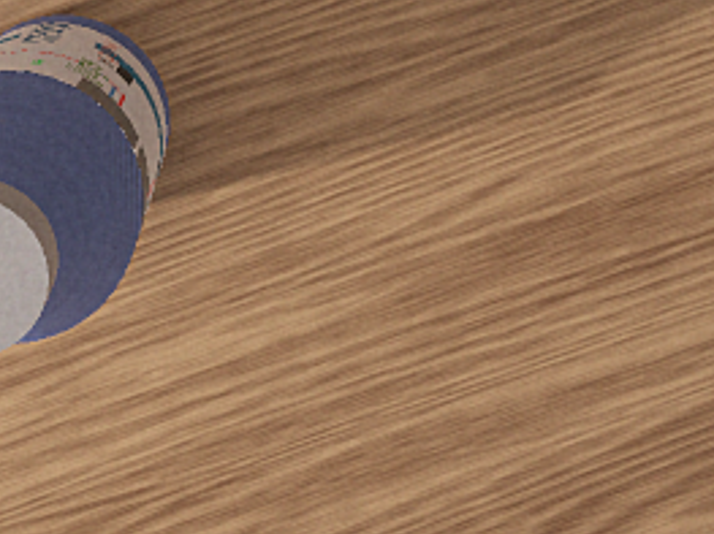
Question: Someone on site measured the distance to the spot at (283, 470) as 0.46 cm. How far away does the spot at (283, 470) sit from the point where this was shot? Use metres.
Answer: Roughly 0.46 meters. The 0.46 cm figure must have the wrong number or unit.

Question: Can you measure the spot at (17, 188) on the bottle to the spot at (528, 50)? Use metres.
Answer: It's about 0.17 meters.

